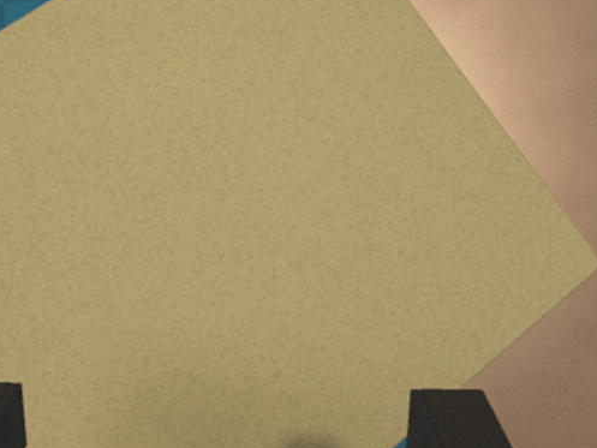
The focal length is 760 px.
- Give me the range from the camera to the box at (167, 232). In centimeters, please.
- Approx. 17.4 centimetres.
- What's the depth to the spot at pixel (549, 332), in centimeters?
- Approx. 25.1 centimetres.
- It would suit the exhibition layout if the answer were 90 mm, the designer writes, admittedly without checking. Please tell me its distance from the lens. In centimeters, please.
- Approx. 25.1 centimetres.
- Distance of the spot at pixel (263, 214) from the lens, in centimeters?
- Approx. 17.9 centimetres.
